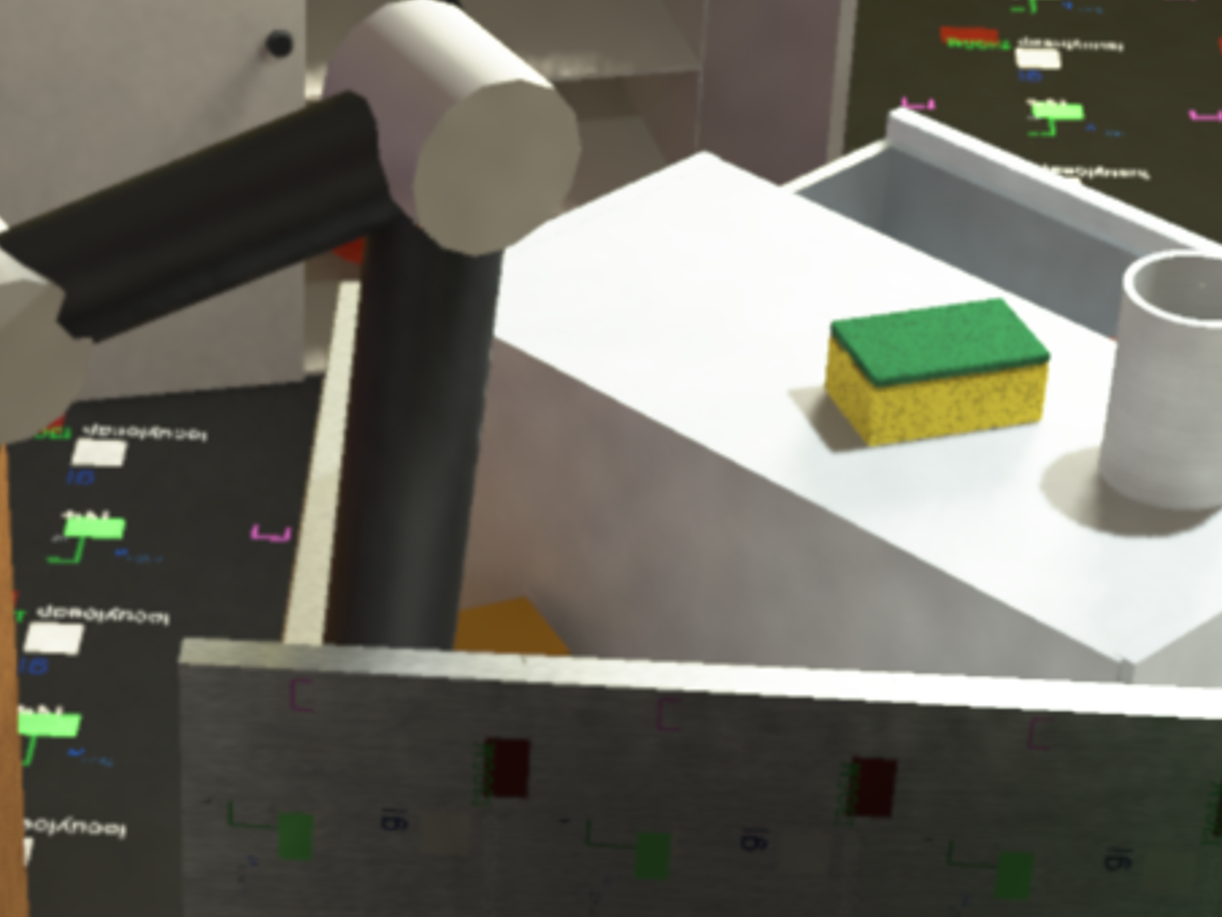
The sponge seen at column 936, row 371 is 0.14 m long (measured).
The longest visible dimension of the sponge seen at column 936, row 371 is 0.14 m.
